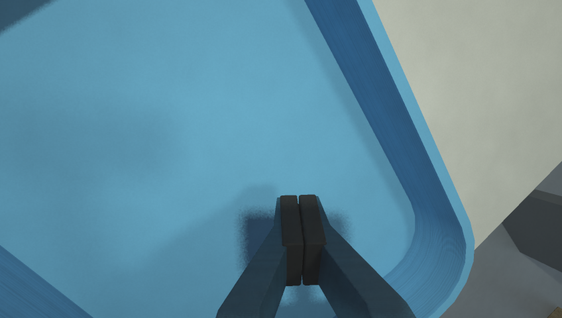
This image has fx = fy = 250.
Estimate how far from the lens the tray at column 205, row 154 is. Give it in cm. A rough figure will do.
~14 centimetres
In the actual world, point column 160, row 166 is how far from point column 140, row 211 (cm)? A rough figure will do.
~3 centimetres
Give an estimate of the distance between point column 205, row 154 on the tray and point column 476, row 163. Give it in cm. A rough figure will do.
~19 centimetres
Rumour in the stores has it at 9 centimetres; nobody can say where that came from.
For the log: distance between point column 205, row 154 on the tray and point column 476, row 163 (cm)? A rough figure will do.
~19 centimetres
